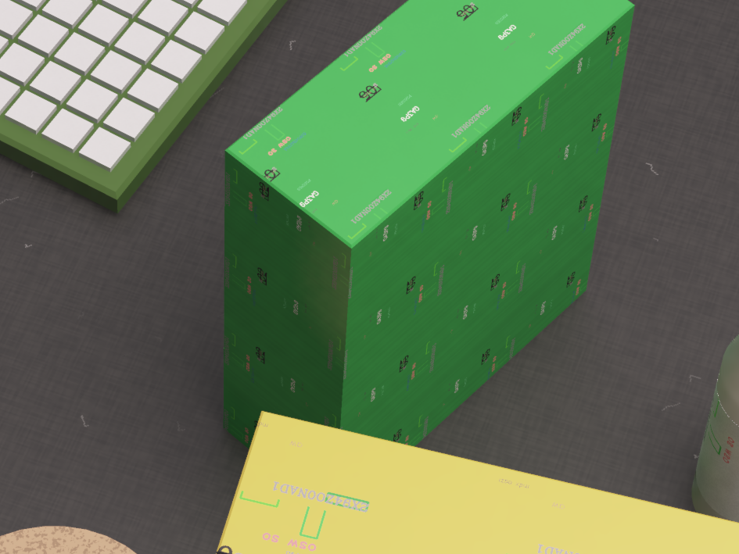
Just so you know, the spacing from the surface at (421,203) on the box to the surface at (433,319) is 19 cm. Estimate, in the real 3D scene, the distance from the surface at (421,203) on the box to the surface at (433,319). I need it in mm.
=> 190 mm
